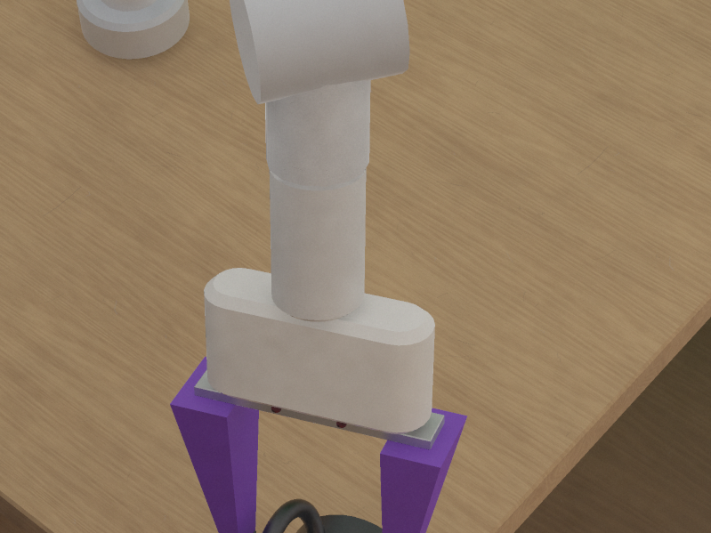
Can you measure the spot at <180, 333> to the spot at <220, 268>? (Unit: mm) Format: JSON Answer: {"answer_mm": 58}
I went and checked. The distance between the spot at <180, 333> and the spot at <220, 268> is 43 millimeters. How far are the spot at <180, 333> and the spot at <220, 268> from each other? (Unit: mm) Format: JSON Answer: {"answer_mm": 43}
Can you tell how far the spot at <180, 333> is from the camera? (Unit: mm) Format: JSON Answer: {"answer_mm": 922}
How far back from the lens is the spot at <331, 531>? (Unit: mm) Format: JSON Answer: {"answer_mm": 778}
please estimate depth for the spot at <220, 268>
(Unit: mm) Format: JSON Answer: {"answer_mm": 946}
